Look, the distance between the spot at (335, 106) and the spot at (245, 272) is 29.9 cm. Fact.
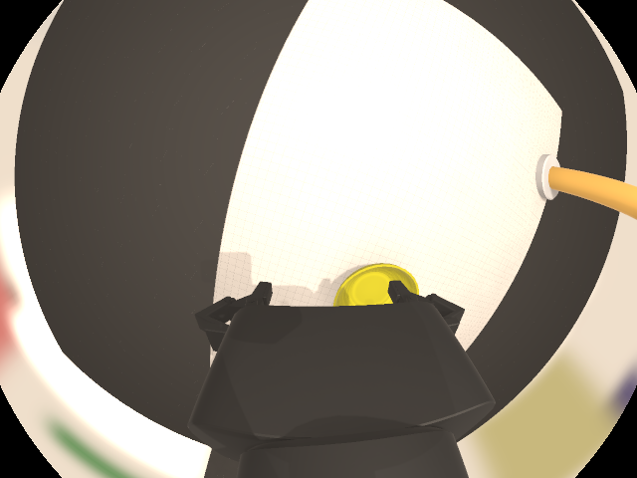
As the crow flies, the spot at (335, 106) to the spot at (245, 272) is 29.9 cm.
